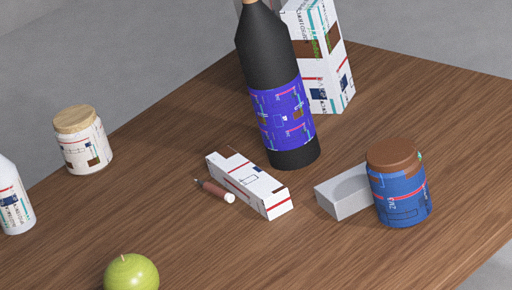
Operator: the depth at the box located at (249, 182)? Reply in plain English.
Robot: Roughly 2.29 m.
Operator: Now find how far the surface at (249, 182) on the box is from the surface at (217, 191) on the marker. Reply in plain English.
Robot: About 0.08 m apart.
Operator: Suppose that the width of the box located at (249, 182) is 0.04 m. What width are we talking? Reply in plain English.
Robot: 0.04 m
